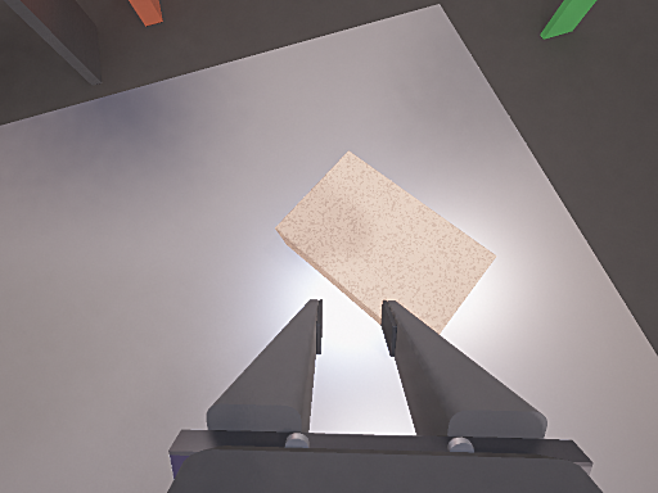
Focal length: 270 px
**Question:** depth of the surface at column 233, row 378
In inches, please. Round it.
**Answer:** ~10 in

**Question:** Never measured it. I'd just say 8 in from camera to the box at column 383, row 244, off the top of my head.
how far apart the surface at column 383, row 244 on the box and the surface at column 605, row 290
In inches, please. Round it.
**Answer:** ~9 in

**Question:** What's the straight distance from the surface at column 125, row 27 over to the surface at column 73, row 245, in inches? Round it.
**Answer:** ~71 in

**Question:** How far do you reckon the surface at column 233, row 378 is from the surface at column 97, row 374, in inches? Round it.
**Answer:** ~5 in

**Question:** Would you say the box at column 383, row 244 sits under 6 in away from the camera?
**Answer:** Nope

